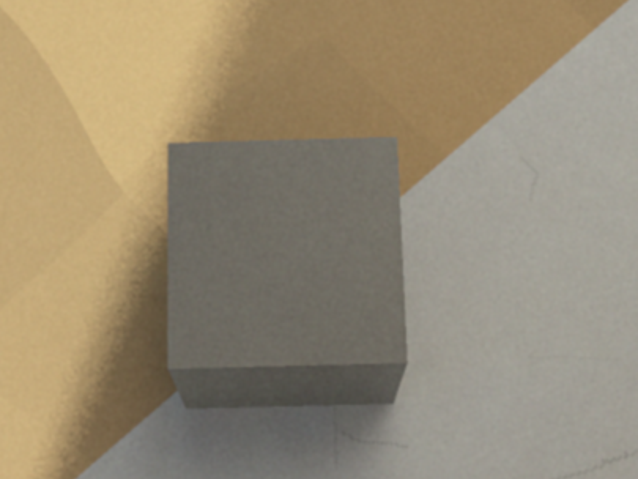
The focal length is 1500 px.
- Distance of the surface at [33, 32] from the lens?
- Roughly 12.3 inches from the viewpoint.
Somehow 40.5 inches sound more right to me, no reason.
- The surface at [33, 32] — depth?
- 12.3 inches or so.
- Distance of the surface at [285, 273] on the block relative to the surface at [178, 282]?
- My estimate is 0.7 inches.
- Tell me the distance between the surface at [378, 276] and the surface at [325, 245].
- Straight line: 0.4 inches.
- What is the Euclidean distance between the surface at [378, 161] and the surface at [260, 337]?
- Around 1.5 inches.
